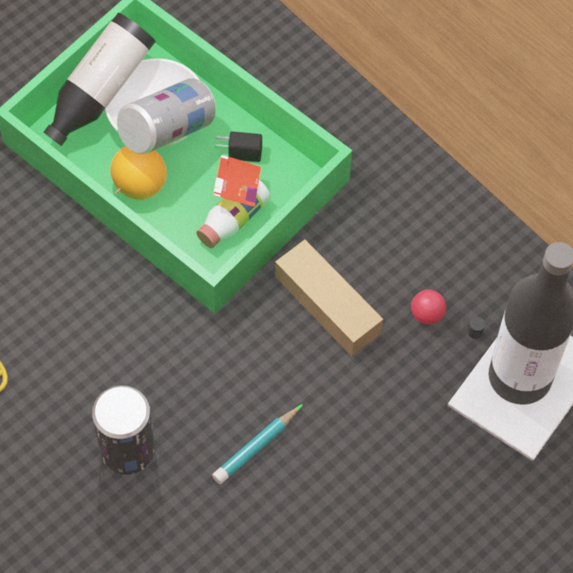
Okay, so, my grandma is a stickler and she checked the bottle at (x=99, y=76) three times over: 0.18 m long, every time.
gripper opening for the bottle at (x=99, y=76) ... 0.06 m
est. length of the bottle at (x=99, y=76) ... 0.18 m
